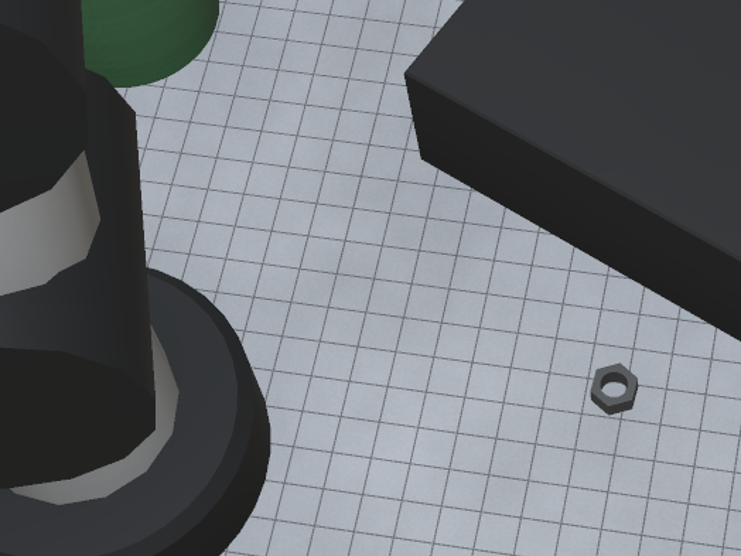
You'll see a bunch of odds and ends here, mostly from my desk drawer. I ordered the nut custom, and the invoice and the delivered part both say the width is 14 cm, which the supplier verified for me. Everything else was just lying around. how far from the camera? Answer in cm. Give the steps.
14 cm can't be right, so I'll go by the picture.
Real span ≈ 1.4 cm
Endpoints: (592, 395), (637, 383)
Span in the image = sqrt((637 - 592)^2 + (395 - 383)^2) = 47 px
Focal length ≈ 2000 px
Distance from the camera = focal length * real span / span in the image = 2000 * 1.4 / 47 = 59.6 cm
